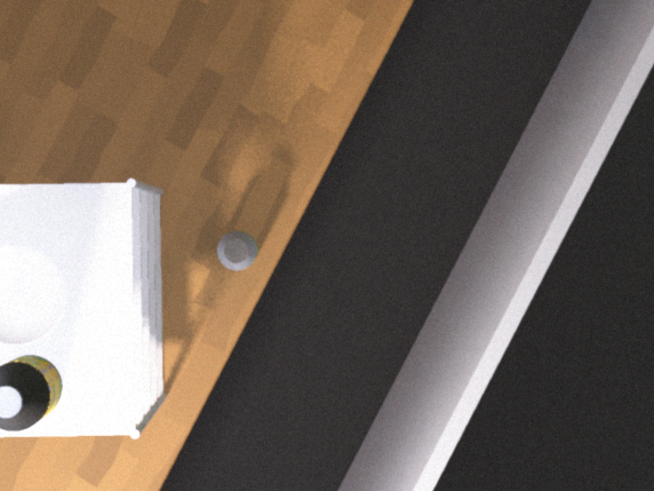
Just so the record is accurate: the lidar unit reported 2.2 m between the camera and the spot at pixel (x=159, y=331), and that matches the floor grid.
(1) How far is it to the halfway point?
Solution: 1.1 m
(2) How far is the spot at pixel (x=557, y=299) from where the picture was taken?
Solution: 2.83 m
